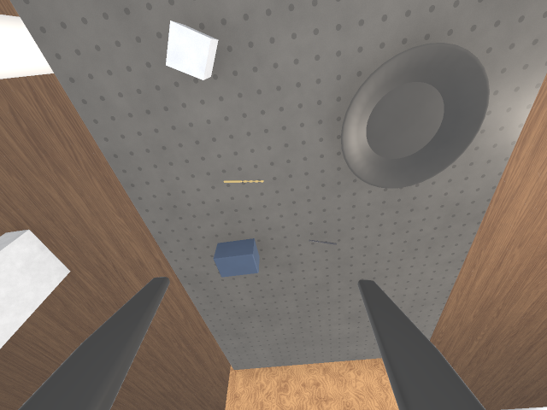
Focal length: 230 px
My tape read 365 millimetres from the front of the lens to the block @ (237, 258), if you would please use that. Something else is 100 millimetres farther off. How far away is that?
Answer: 465 millimetres
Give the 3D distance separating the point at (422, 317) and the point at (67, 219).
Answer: 1696 millimetres
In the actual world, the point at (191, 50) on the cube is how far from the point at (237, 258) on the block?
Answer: 274 millimetres
